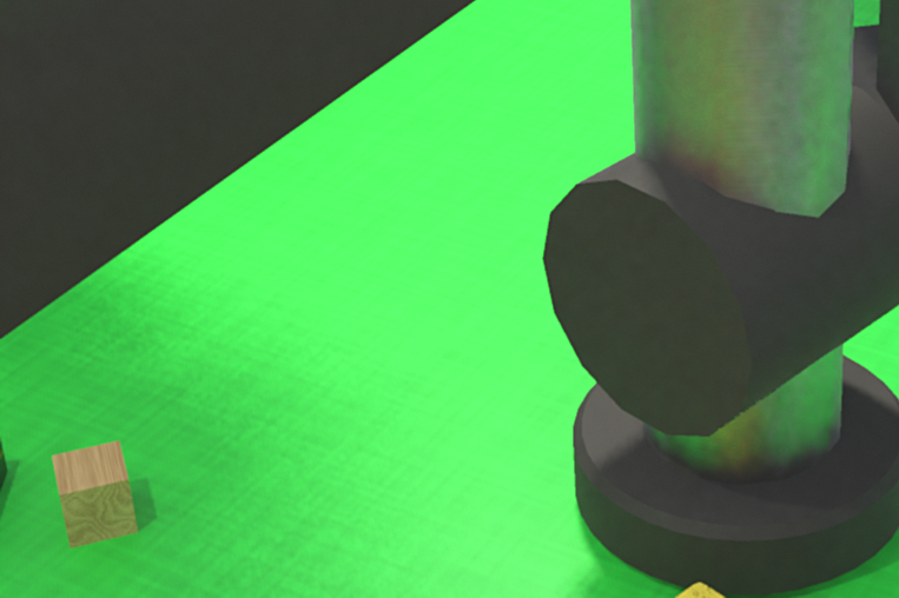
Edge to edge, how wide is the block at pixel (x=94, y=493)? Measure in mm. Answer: The span of the block at pixel (x=94, y=493) from edge to edge is 27 millimeters.
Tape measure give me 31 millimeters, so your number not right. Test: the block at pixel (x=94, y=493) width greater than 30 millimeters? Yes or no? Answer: yes
